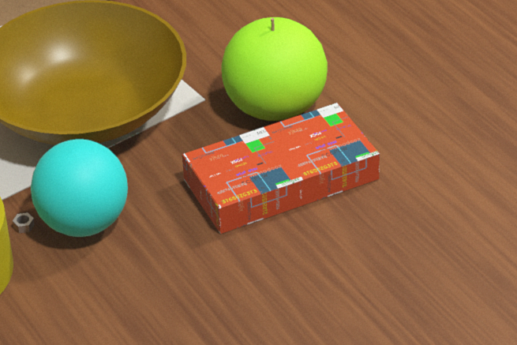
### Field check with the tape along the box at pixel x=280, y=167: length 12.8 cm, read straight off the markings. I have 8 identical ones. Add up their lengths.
102.4 cm

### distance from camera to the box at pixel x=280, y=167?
around 116.4 cm

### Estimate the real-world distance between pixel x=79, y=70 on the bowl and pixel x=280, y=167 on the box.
around 21 cm

